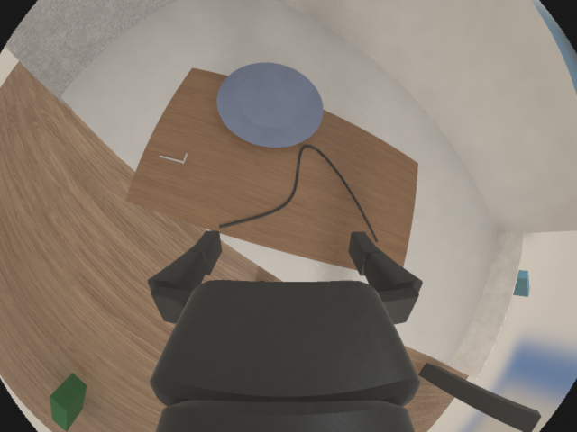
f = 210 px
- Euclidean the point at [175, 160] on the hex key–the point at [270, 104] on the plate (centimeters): 21.7
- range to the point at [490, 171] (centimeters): 49.2
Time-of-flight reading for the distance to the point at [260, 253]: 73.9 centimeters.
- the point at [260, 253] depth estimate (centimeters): 73.9
